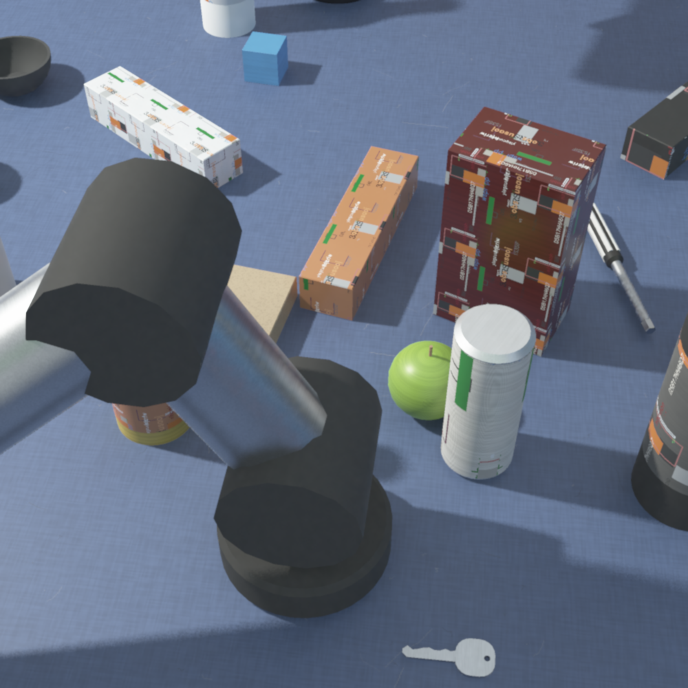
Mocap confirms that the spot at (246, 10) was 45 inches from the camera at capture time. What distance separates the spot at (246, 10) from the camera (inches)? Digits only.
45
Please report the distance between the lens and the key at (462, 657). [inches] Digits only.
25.5
